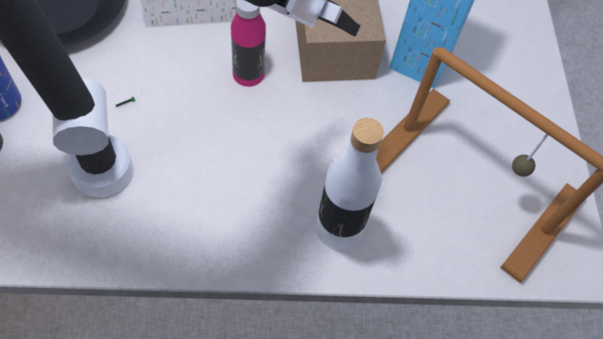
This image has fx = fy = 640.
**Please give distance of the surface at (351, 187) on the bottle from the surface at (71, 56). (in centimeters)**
49.3 cm.

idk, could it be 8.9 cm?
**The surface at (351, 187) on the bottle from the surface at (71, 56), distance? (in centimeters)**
49.3 cm.

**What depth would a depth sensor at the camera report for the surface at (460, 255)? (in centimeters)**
81.4 cm.

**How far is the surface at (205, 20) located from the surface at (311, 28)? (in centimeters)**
19 cm.

